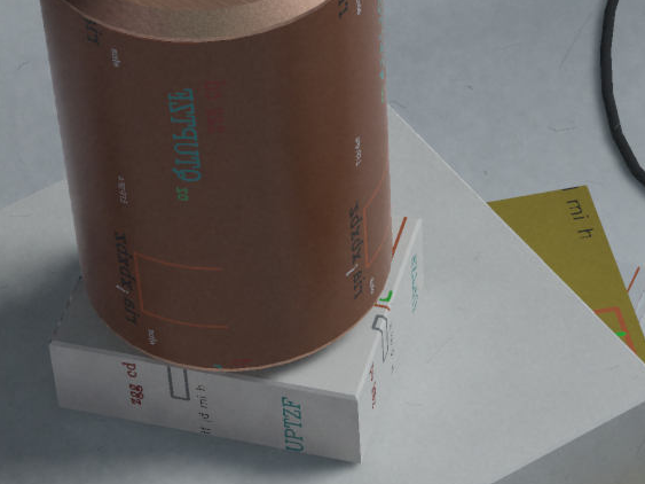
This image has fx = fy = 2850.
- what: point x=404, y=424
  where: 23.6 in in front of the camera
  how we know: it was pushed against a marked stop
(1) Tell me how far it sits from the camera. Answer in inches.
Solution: 23.6 in
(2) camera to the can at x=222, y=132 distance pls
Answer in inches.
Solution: 20.9 in
